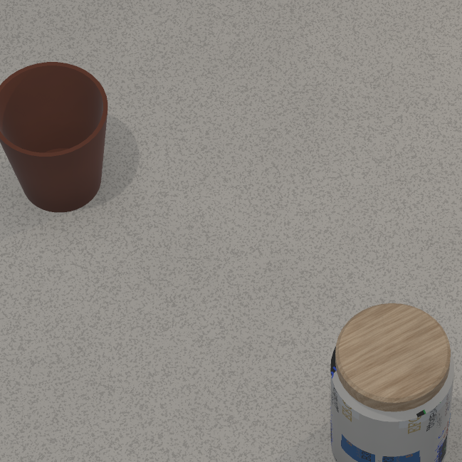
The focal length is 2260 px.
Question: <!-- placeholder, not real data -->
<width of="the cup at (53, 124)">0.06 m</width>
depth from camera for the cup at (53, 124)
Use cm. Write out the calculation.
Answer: Real size ~ 7.2 cm
Edges: (8, 159), (107, 110)
Size in pixels = sqrt((107 - 8)**2 + (159 - 110)**2) = 110 px
Distance = focal length * real size / size in pixels = 2260 * 7.2 / 110 = 147.9 cm
